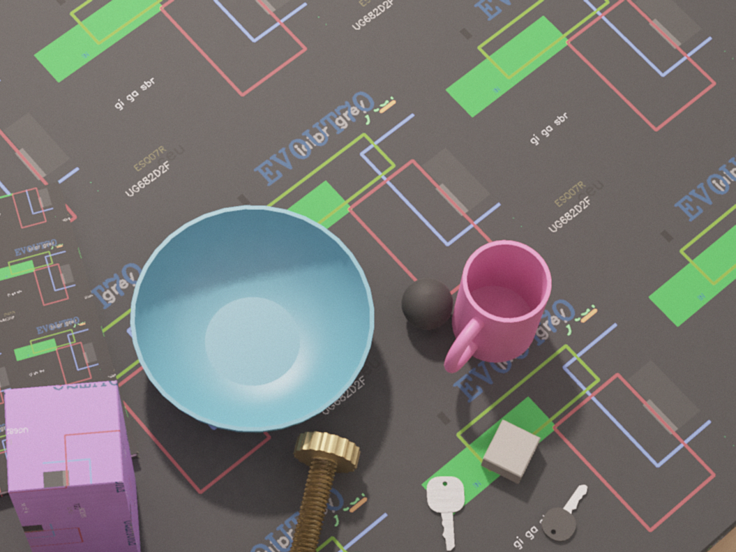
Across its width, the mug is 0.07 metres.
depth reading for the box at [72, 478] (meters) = 1.37
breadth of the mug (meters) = 0.07
